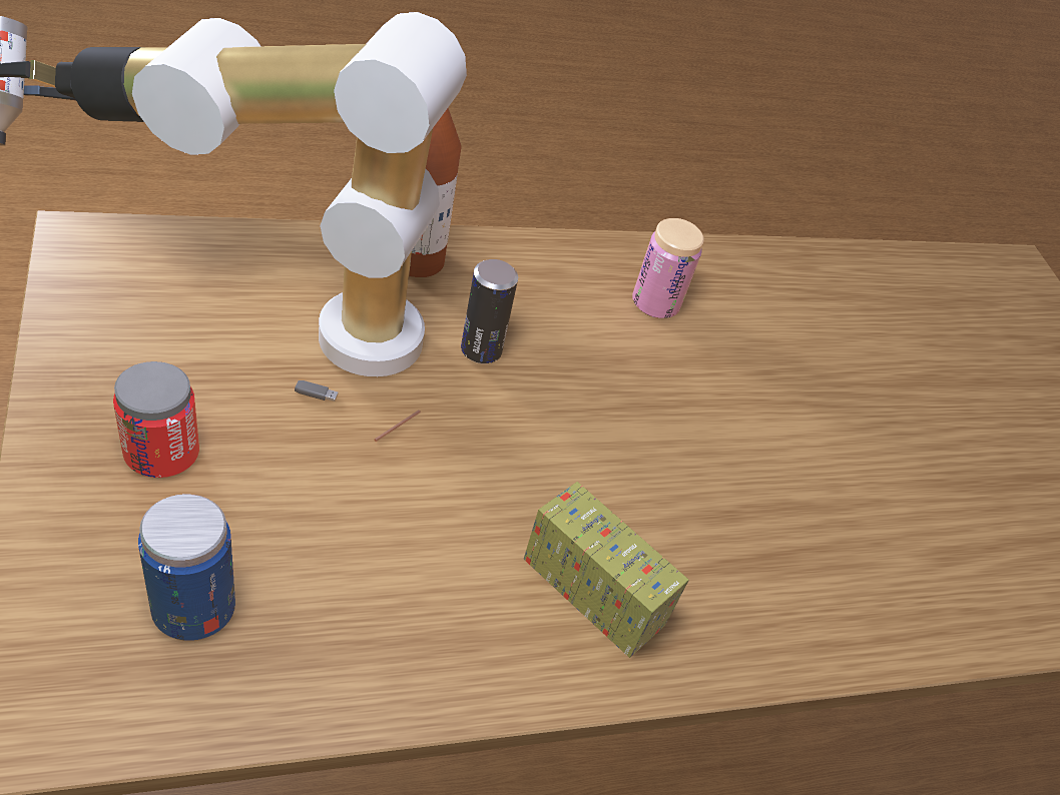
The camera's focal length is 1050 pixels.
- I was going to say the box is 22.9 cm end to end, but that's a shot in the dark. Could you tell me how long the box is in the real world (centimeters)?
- 17.7 cm
